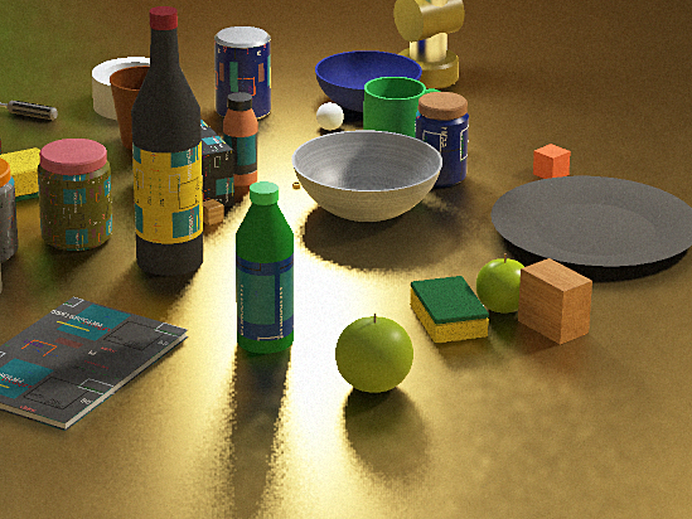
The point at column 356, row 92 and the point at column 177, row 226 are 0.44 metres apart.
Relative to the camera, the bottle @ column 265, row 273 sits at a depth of 1.87 metres.
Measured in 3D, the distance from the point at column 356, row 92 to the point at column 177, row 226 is 0.44 metres.
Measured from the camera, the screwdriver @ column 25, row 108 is 2.41 metres away.
